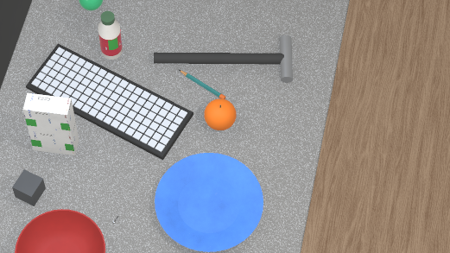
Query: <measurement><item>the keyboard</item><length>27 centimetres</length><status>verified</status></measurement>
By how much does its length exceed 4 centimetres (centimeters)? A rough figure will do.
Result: 23 centimetres
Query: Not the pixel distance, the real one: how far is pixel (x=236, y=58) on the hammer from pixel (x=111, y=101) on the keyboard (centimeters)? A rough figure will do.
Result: approx. 23 centimetres
